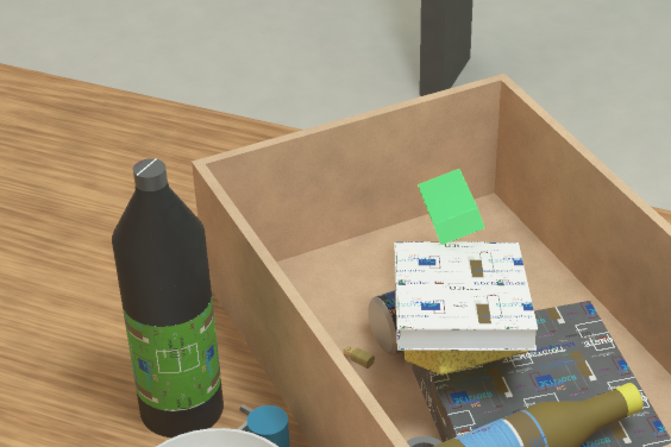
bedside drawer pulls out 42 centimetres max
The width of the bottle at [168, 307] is 9 centimetres.
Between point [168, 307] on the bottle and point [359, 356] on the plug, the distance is 26 centimetres.
